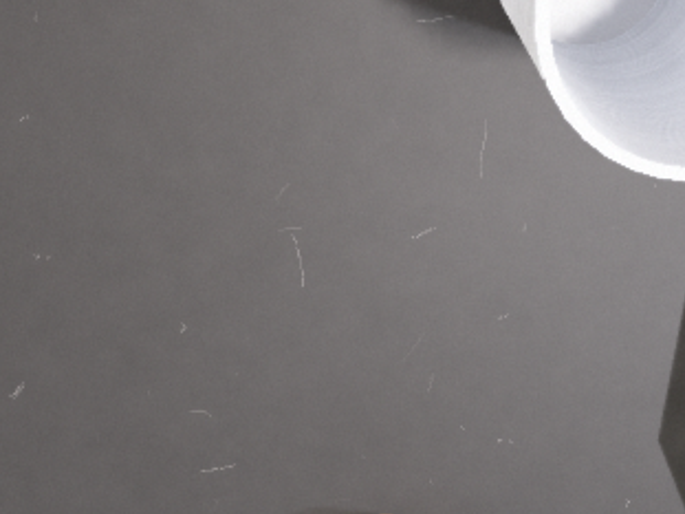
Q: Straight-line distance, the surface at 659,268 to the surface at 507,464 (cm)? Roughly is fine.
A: 8 centimetres
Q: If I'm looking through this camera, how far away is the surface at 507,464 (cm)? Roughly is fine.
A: 40 centimetres
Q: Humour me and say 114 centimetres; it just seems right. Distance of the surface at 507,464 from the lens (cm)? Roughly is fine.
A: 40 centimetres
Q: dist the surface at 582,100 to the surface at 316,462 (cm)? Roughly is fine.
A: 17 centimetres
